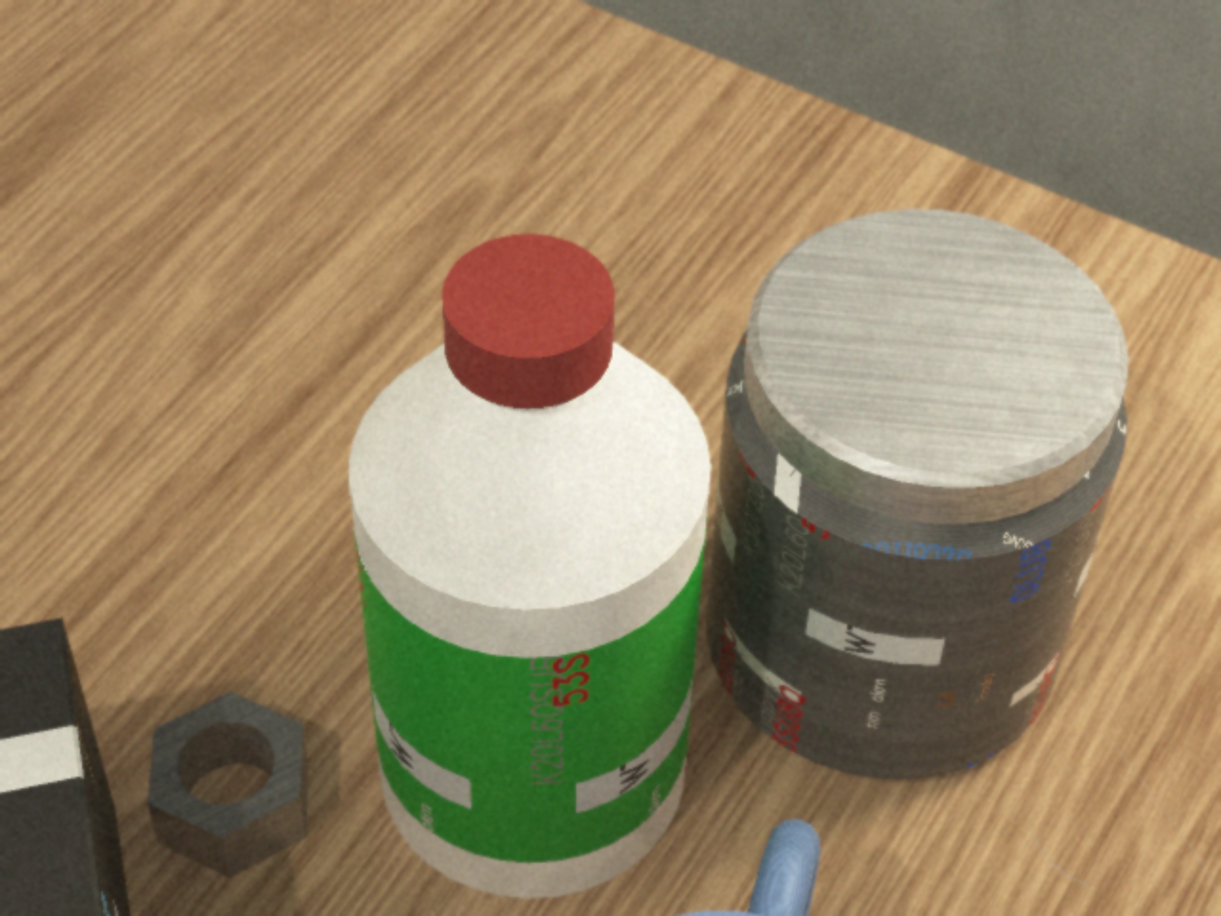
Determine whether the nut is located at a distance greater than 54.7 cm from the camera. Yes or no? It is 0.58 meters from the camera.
Yes
